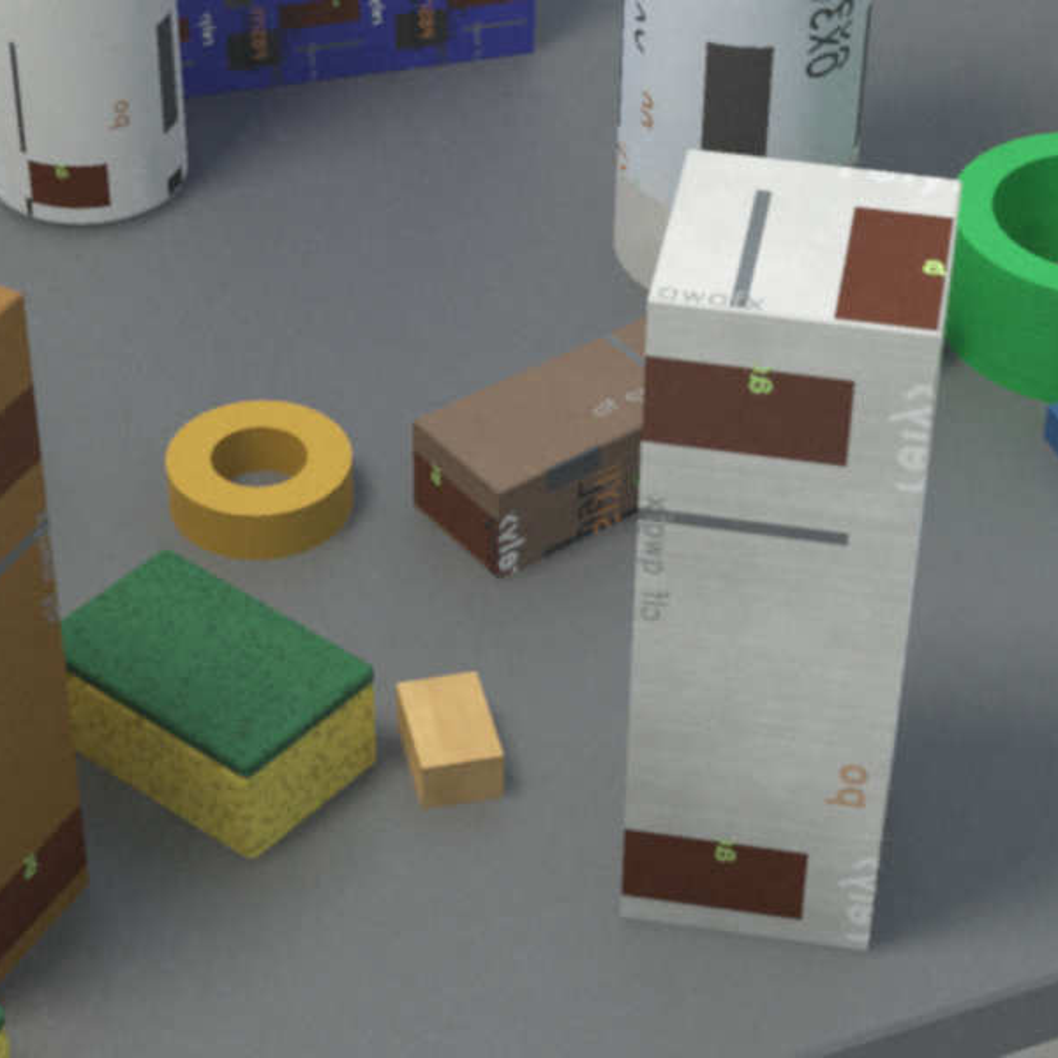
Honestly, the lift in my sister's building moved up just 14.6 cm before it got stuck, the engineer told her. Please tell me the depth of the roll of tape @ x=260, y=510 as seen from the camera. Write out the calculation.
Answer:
Real size ≈ 5.9 cm
Edge pixels: (168, 480), (351, 480)
Size in the image = 351 − 168 = 183 px
Focal length ≈ 3120 px
Depth = focal length × real size / size in the image = 3120 × 5.9 / 183 = 100.6 cm
